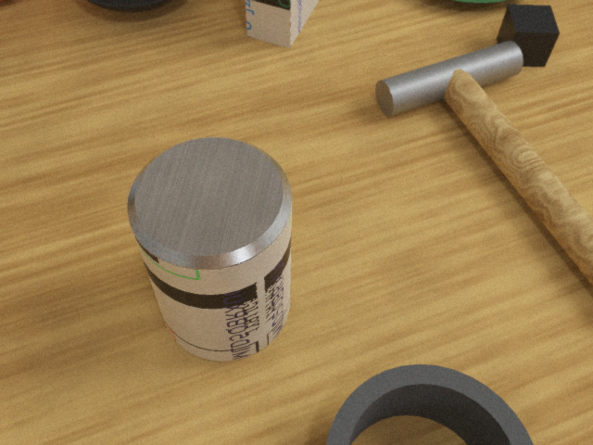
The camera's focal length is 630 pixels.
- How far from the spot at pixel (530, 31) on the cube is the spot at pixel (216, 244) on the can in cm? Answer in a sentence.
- Measured in 3D, the distance from the spot at pixel (216, 244) on the can to the spot at pixel (530, 31) on the cube is 32.6 centimeters.
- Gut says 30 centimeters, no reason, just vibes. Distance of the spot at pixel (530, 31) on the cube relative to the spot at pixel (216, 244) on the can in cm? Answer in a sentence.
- The straight-line distance between the spot at pixel (216, 244) on the can and the spot at pixel (530, 31) on the cube is 32.6 centimeters.
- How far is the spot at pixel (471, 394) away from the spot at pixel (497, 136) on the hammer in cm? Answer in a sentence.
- The distance from the spot at pixel (497, 136) on the hammer to the spot at pixel (471, 394) is 19.4 centimeters.
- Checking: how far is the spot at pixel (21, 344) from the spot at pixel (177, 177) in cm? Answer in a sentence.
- A straight line from the spot at pixel (21, 344) to the spot at pixel (177, 177) would be 15.2 centimeters long.
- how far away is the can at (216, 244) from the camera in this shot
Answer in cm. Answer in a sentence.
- The can at (216, 244) has a depth from the camera of 26.6 centimeters.
